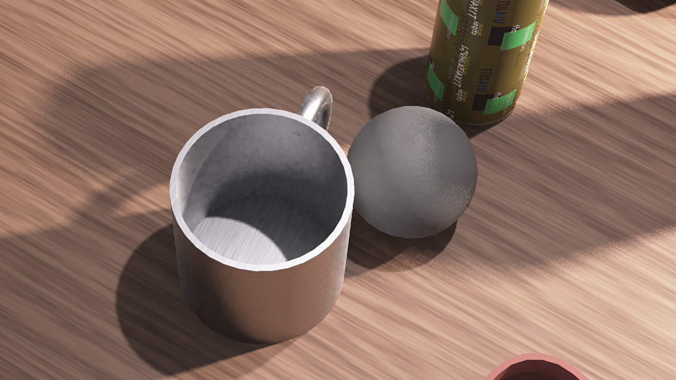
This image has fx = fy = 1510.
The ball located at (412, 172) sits 29 inches from the camera.
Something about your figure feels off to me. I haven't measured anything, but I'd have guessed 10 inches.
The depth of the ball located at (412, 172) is 29 inches.
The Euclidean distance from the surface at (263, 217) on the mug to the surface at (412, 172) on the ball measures 4 inches.
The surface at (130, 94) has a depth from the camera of 32 inches.
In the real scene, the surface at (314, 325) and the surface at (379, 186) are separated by 3 inches, point to point.
